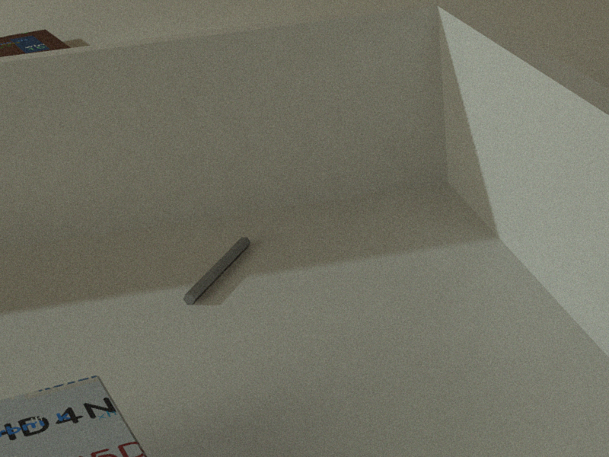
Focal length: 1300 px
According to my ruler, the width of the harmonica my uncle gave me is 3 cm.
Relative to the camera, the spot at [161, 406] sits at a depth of 37 cm.
